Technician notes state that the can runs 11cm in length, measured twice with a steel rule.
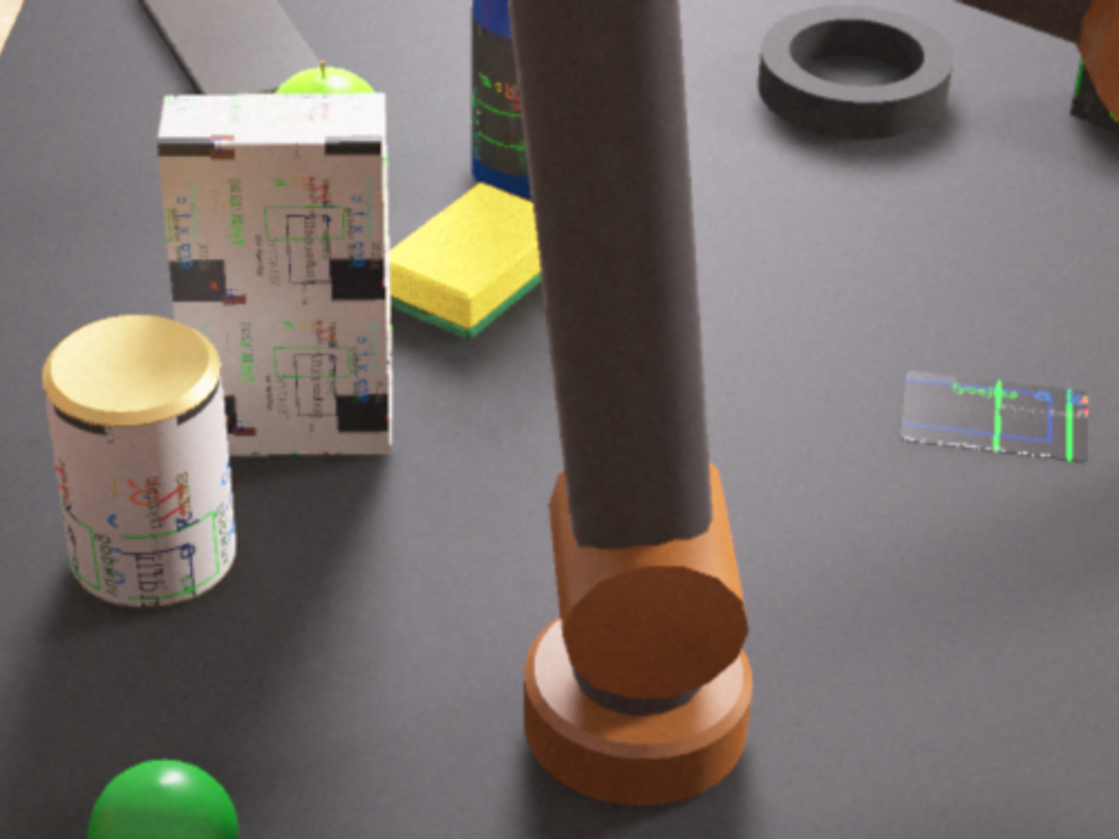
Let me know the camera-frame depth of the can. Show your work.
Real size ≈ 11.0 cm (from the question)
Edge pixels: (123, 316), (164, 604)
Size in the image = √((164 - 123)² + (604 - 316)²) = 291 px
Focal length ≈ 2340 px
Depth = focal length × real size / size in the image = 2340 × 11.0 / 291 = 88.5 cm
